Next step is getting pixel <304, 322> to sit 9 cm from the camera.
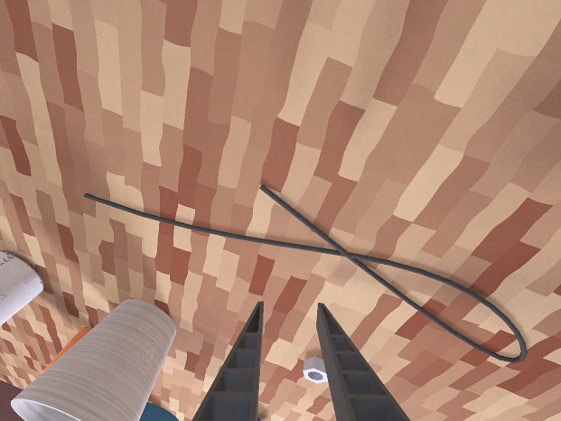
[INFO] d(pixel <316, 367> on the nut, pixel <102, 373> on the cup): 15.5 cm
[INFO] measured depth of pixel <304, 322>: 21.5 cm
